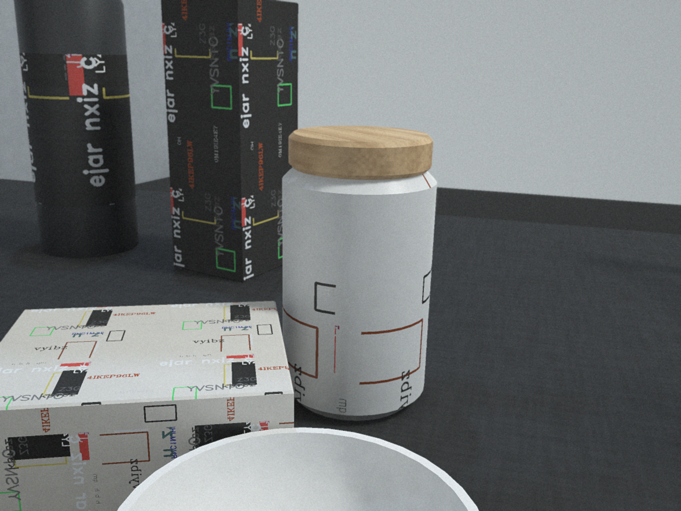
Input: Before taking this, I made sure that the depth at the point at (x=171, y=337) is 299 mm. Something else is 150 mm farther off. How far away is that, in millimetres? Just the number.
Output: 449
